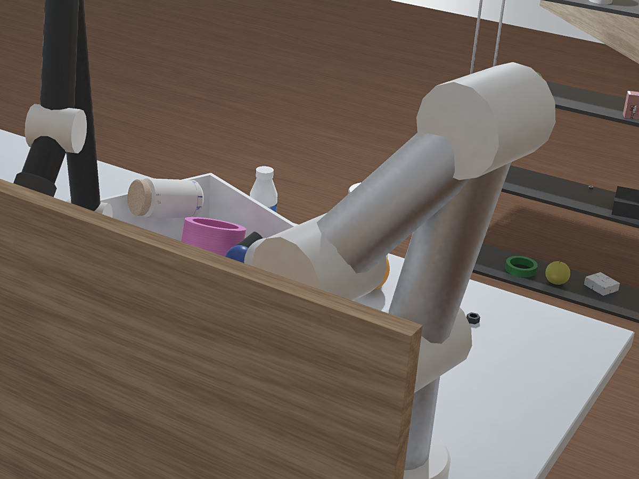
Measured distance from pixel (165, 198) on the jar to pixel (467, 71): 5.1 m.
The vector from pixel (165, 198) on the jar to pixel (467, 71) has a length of 5.1 m.
